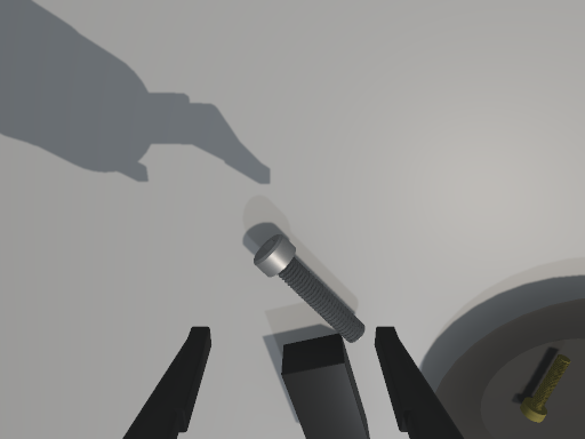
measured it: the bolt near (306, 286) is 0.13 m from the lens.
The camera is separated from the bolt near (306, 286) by 0.13 m.
